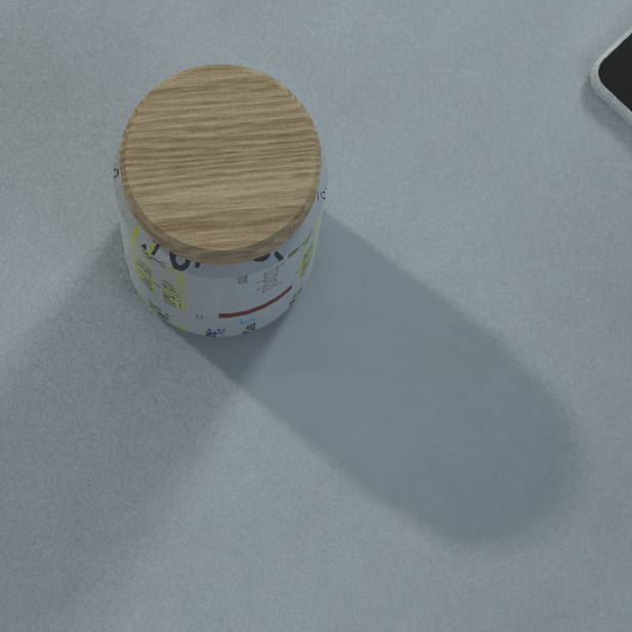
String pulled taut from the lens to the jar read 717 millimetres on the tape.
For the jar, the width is 73 millimetres.
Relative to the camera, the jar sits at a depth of 717 millimetres.
